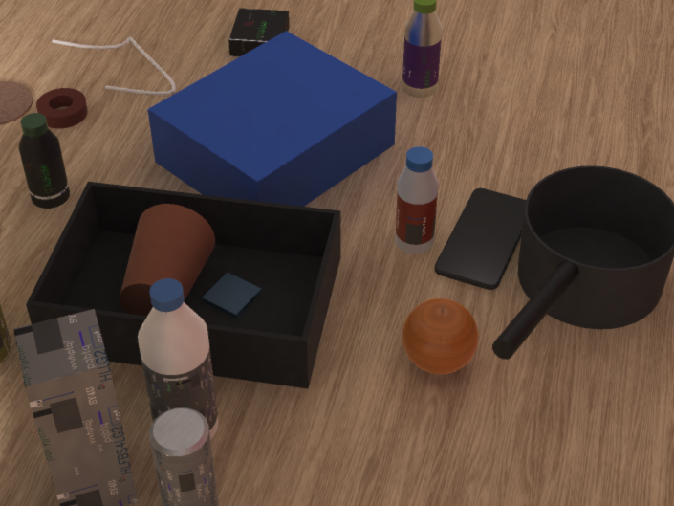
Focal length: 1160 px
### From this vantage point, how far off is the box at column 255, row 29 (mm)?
The box at column 255, row 29 has a depth from the camera of 1658 mm.

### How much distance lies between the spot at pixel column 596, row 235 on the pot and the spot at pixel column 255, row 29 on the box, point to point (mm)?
A string stretched from the spot at pixel column 596, row 235 on the pot to the spot at pixel column 255, row 29 on the box would measure 590 mm.

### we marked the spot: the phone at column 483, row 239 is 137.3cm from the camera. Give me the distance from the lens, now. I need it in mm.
Along the camera's viewing axis, the phone at column 483, row 239 is 1373 mm out.

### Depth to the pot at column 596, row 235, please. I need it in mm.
The z-distance from the camera to the pot at column 596, row 235 is 1384 mm.

